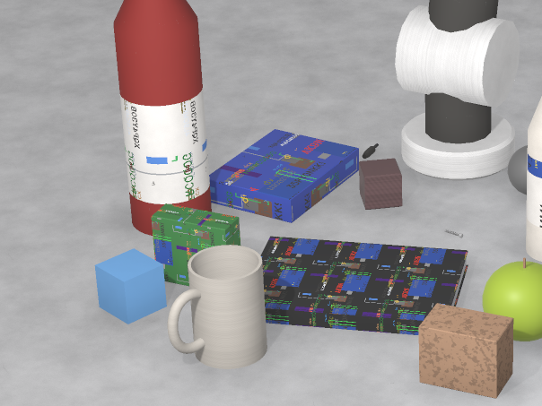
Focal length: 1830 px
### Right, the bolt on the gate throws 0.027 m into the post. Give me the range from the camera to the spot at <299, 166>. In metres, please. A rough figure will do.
2.1 m

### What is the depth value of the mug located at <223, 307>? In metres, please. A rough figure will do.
1.7 m

